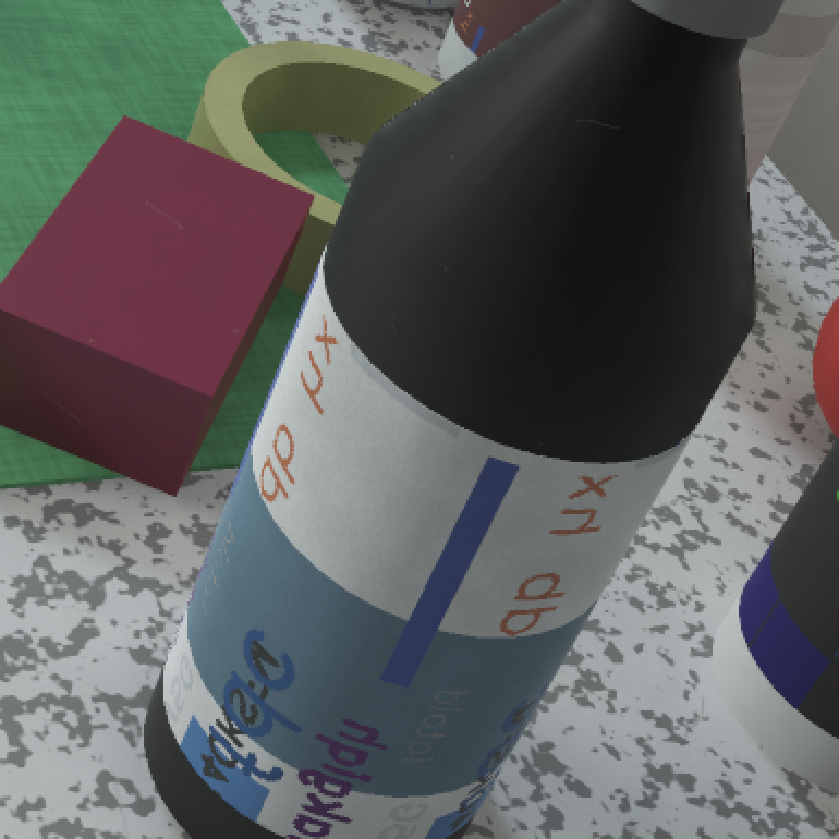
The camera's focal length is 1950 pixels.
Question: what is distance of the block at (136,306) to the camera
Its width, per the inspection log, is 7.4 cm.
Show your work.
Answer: True span = 7.4 cm, as given
Endpoints: (22, 253), (249, 349)
Span in pixels = √((249 - 22)² + (349 - 253)²) = 246 px
Depth = focal length · true span / span in pixels = 1950 · 7.4 / 246 = 58.7 cm
